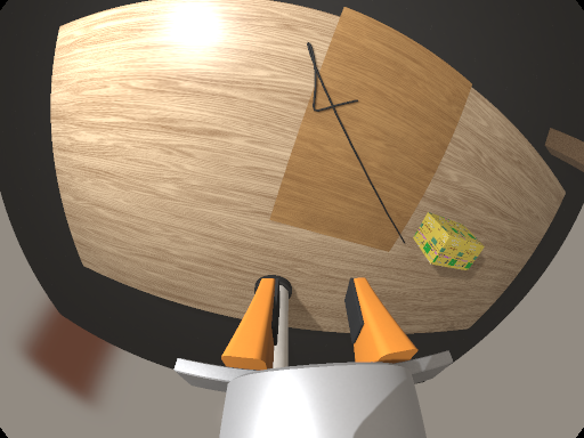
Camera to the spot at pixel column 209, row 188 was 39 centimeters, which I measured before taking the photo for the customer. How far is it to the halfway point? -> It works out to 19.5 centimeters.
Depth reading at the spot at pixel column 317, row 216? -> 41.9 centimeters from the camera.
